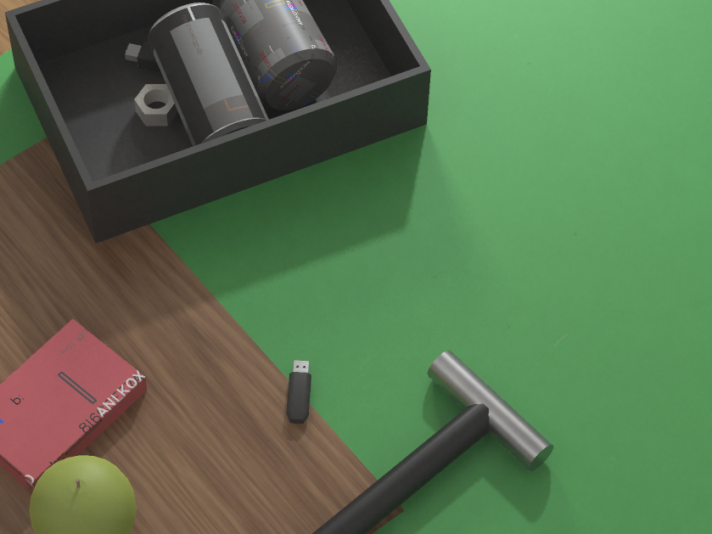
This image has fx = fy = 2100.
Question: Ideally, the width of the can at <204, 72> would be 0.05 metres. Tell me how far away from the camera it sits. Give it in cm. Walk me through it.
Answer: Actual size: about 6.4 cm
Edge pixels: (168, 87), (240, 56)
Size in pixels = sqrt((240 - 168)^2 + (87 - 56)^2) = 78 px
Depth = focal length * actual size / size in pixels = 2100 * 6.4 / 78 = 172.3 cm
